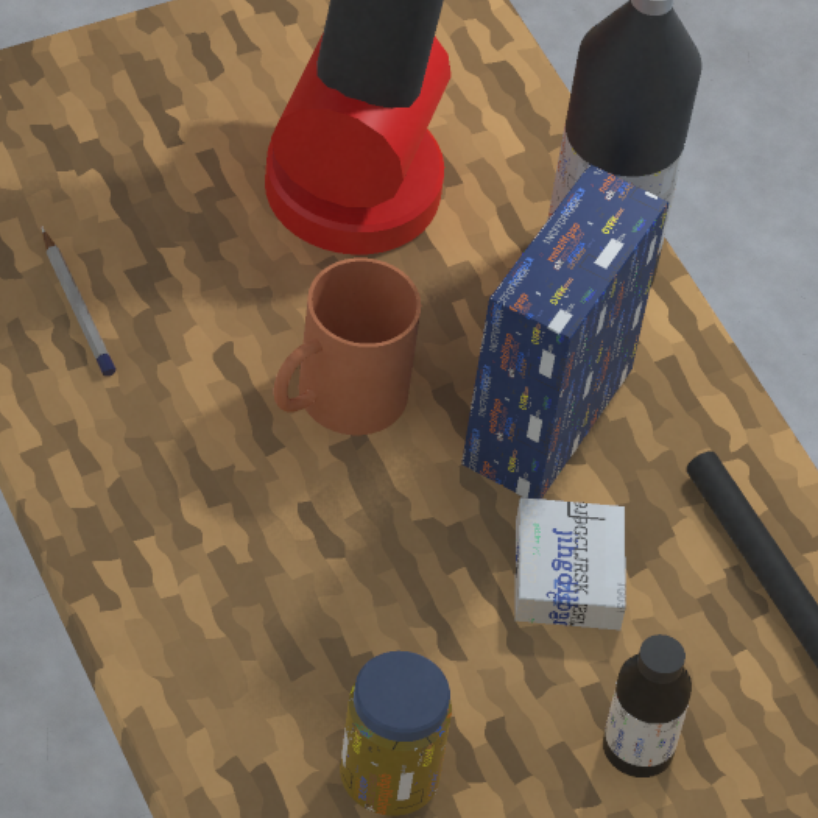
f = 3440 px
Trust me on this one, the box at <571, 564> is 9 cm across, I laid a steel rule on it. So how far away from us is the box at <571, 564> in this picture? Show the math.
Actual span = 9.0 cm (your figure)
Opposite edges: (517, 562), (624, 564)
Apparent span = √((624 − 517)² + (564 − 562)²) = 107 px
Distance from the camera = focal length × actual span / apparent span = 3440 × 9.0 / 107 = 289.3 cm
